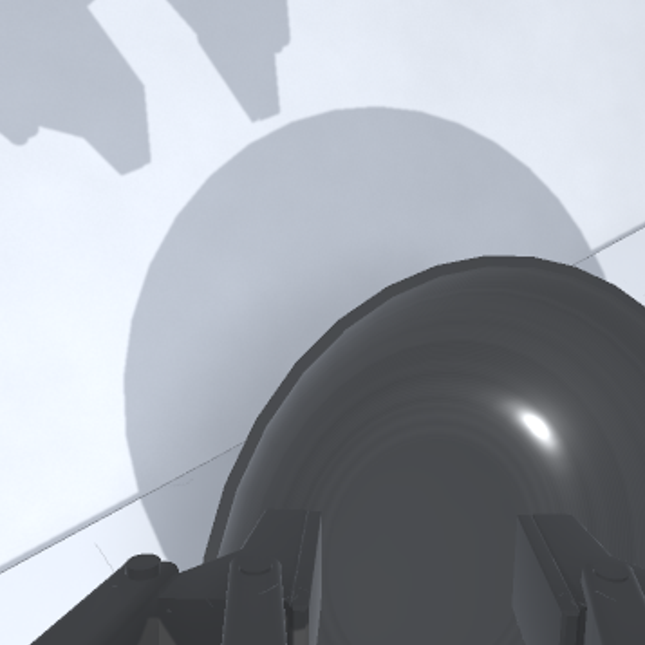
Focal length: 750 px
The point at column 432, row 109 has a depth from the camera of 25.9 centimeters.
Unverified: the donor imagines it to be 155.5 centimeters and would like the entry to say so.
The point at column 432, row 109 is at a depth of 25.9 centimeters.
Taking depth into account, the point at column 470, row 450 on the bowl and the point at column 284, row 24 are 15 centimeters apart.
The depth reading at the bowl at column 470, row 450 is 24.7 centimeters.
